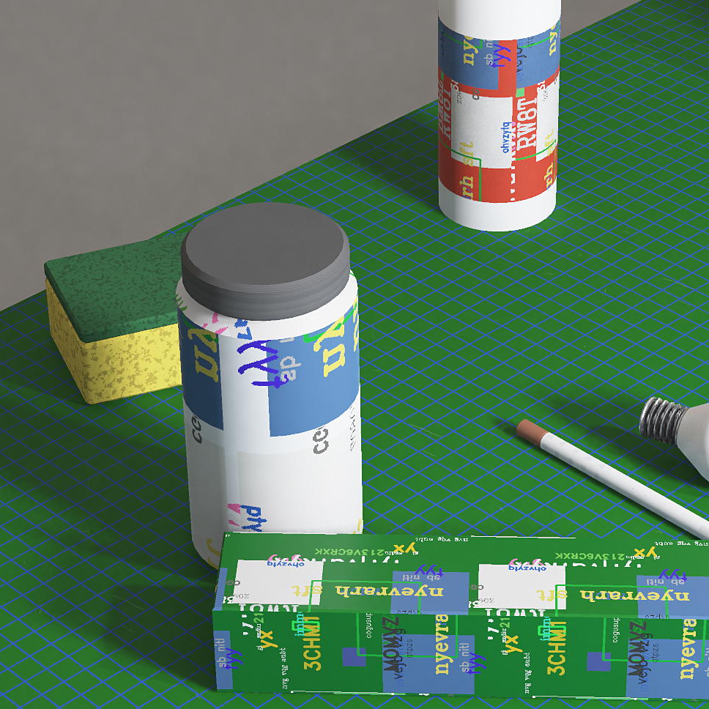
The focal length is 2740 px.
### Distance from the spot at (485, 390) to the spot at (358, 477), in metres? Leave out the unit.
0.13

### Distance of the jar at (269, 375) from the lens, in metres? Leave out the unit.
0.97

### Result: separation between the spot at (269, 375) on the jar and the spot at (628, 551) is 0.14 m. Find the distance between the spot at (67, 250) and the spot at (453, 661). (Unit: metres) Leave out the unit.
1.7

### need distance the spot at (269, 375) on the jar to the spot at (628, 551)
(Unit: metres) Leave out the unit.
0.14

